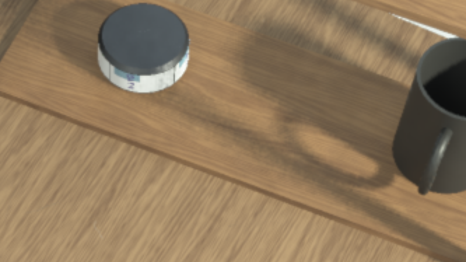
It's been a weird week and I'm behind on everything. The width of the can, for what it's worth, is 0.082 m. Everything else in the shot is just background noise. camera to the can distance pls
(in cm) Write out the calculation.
Actual span = 8.2 cm (your figure)
Endpoints: (98, 47), (188, 47)
Span in pixels = 188 − 98 = 90 px
Focal length ≈ 1320 px
Depth = focal length × actual span / span in pixels = 1320 × 8.2 / 90 = 120.3 cm
